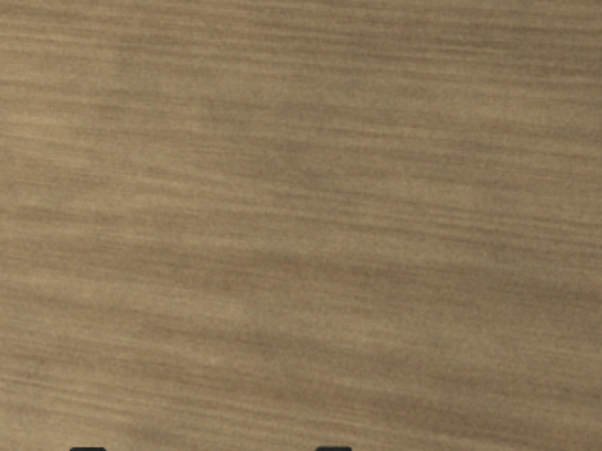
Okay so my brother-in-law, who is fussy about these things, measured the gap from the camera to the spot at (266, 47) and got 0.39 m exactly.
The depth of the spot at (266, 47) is 0.39 m.
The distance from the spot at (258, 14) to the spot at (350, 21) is 0.055 m.
